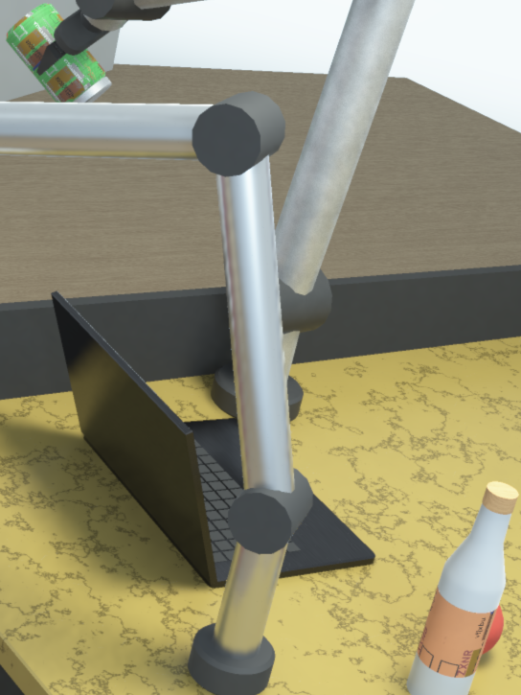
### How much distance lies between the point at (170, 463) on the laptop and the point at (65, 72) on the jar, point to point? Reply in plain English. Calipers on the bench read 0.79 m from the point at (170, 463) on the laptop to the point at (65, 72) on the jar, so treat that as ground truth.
It comes to 0.79 m.

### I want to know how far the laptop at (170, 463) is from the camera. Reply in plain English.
1.42 m.

